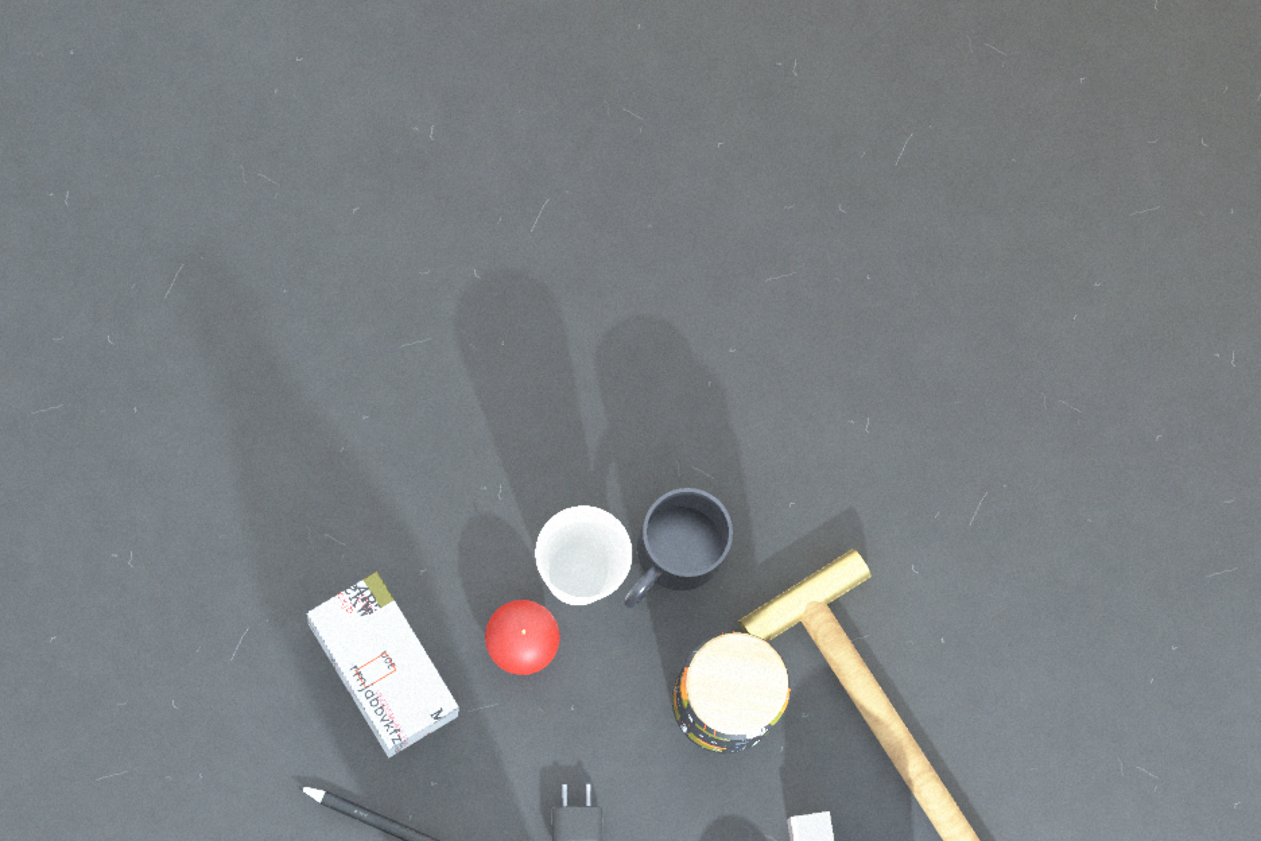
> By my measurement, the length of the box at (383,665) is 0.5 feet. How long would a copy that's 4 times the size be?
2 feet
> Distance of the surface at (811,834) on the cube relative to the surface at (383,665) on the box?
~1.4 feet
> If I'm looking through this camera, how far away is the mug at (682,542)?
~13 feet
